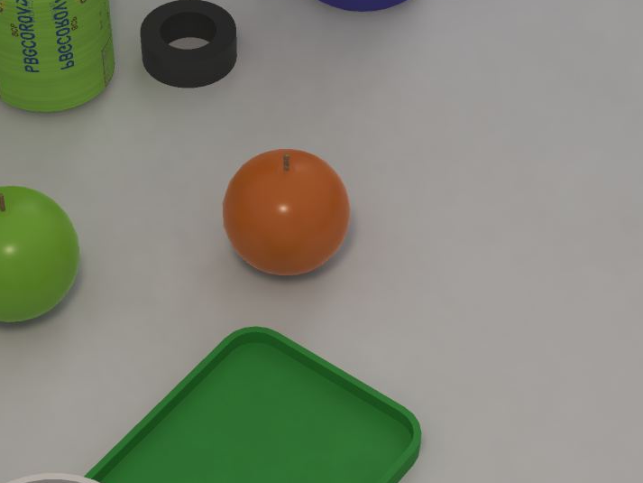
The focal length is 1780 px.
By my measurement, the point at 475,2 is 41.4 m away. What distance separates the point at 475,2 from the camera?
About 41.4 inches, going by the photo. Is 41.4 m a typo?

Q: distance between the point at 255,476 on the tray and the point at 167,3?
12.7 inches

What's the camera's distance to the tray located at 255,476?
32.1 inches

